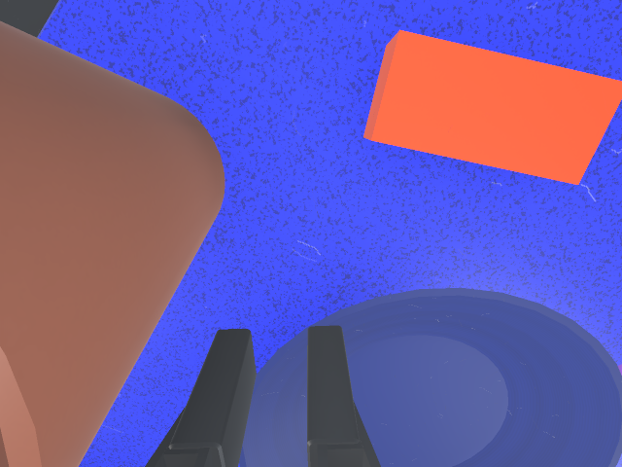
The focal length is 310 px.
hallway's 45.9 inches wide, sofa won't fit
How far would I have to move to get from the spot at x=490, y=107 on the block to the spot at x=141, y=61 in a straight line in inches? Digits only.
4.5

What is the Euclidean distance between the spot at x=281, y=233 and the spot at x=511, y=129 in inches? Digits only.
3.3

